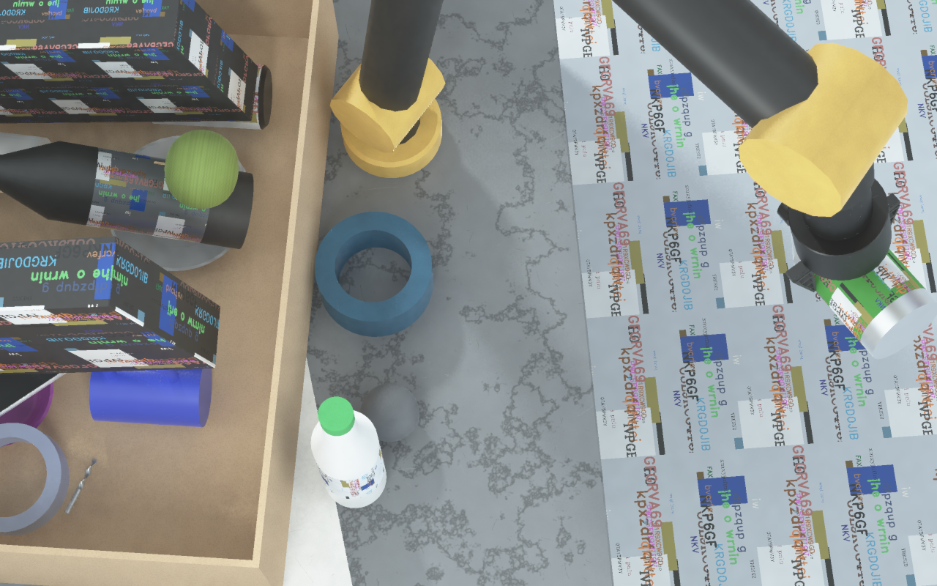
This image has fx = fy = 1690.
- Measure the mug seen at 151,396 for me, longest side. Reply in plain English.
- About 0.11 meters.
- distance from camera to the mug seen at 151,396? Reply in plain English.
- Depth: 1.6 meters.
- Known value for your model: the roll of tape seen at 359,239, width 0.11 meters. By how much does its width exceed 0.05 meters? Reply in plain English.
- Going by the figure you gave, it's 0.06 meters.
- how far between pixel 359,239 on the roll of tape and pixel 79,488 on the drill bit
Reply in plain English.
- Straight line: 0.35 meters.
